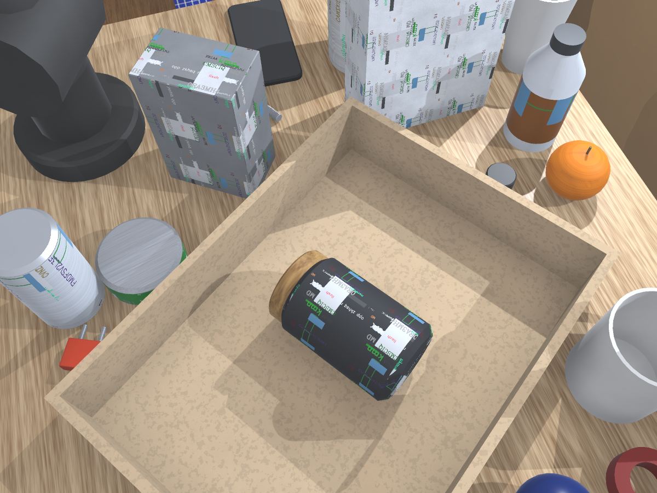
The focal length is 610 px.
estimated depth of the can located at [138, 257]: 59 cm
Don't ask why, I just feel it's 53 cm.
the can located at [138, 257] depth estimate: 59 cm
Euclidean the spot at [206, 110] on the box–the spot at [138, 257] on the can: 16 cm
